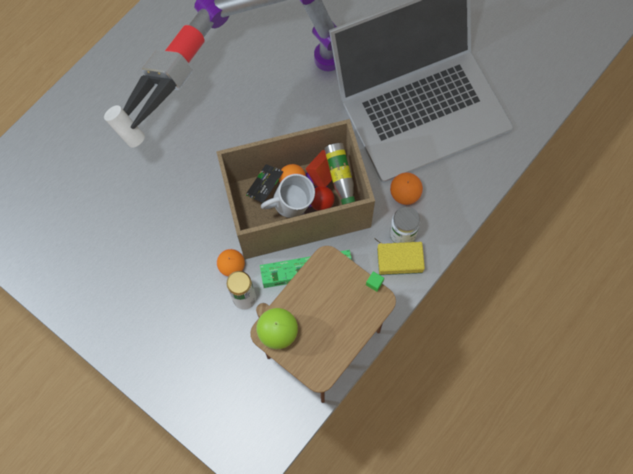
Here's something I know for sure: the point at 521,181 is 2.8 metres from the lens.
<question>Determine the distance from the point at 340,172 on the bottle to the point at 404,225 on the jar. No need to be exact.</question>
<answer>0.2 metres</answer>
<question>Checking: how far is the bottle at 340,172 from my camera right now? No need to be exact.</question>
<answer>1.9 metres</answer>
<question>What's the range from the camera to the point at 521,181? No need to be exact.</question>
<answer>2.8 metres</answer>
